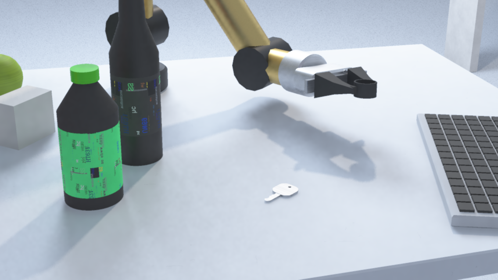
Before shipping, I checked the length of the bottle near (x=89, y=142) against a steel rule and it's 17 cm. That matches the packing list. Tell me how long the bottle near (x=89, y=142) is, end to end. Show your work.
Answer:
Actual size = 17.0 cm (given)
So the length is 17.0 cm.
